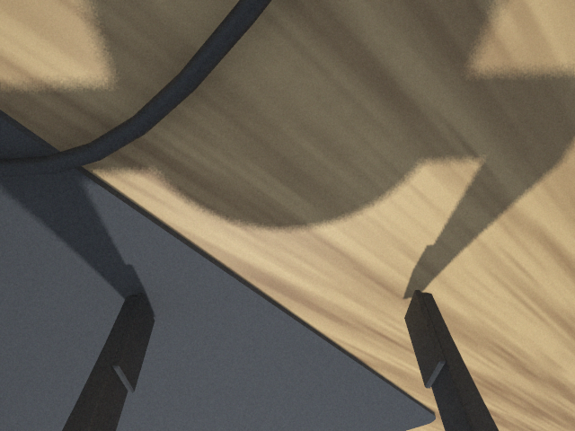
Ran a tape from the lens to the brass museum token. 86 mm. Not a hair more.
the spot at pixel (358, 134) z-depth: 88 mm
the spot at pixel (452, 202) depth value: 104 mm
